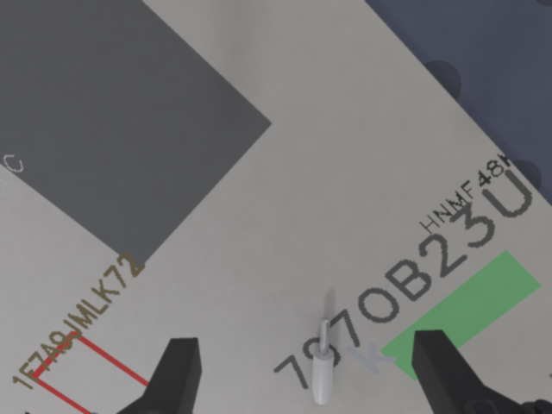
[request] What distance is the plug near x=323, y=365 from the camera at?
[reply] 16.9 centimeters.
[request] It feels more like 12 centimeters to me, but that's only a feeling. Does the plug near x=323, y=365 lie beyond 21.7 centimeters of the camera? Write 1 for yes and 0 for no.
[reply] 0
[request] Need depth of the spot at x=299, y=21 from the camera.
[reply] 13.4 centimeters.
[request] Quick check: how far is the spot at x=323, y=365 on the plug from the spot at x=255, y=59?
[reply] 12.6 centimeters.
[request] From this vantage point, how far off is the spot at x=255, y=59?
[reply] 13.8 centimeters.
